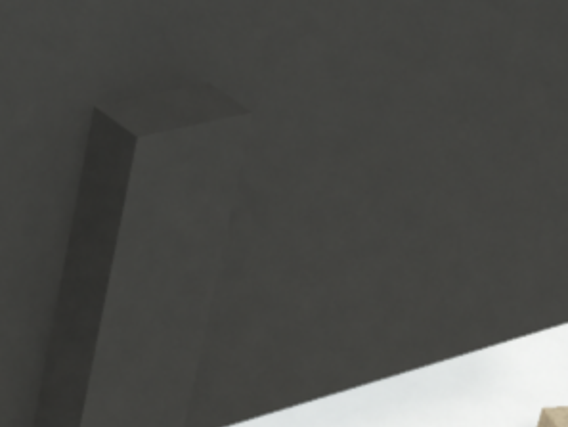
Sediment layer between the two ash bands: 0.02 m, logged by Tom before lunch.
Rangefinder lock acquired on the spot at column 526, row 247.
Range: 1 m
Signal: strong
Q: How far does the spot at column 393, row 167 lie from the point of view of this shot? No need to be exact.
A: 0.93 m.
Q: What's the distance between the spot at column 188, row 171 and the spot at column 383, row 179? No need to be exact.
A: 0.11 m.
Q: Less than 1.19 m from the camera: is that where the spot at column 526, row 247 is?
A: Yes.
